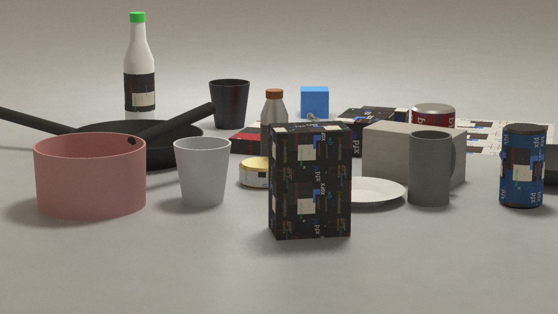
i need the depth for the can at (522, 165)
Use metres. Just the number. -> 1.7
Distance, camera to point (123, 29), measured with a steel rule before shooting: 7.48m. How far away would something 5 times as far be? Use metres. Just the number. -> 37.4
